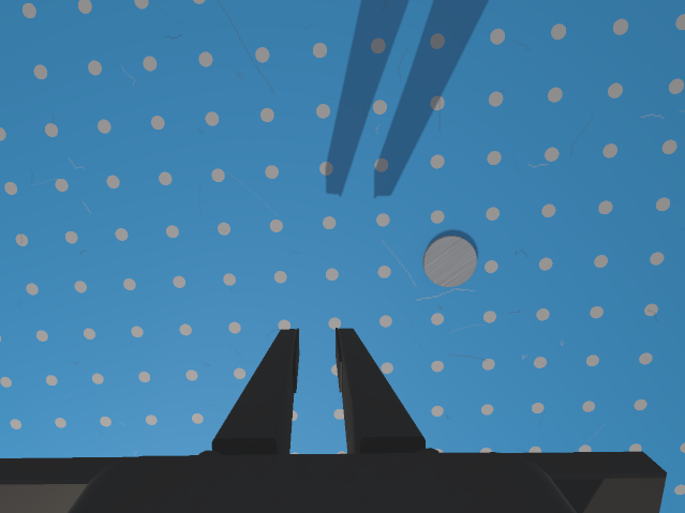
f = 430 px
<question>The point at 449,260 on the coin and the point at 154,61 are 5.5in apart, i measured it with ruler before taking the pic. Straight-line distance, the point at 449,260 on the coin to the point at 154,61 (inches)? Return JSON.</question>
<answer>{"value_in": 5.5}</answer>
